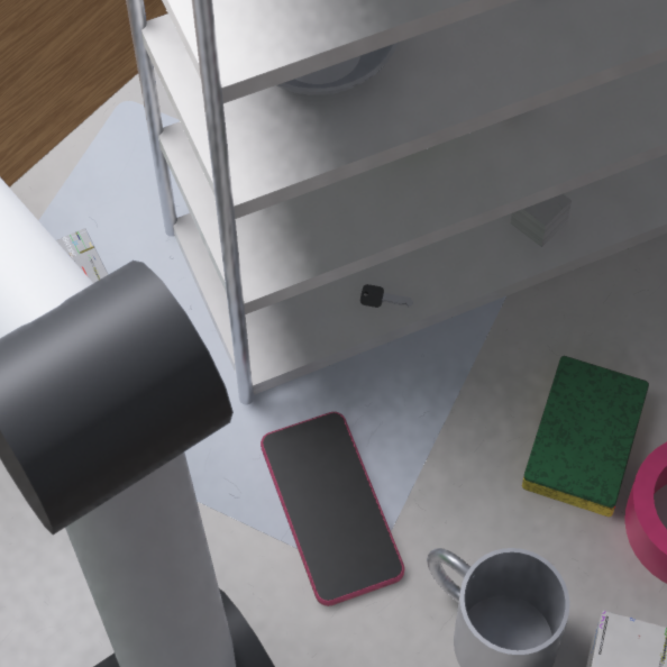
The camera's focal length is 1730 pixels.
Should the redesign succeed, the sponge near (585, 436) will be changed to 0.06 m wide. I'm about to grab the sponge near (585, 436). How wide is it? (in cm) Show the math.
Depth ~ 134.4 cm
Edges: (541, 422), (630, 449)
Span in the image = sqrt((630 - 541)**2 + (449 - 422)**2) = 93 px
Actual span = depth * span in the image / focal length = 134.4 * 93 / 1730 = 7.2 cm
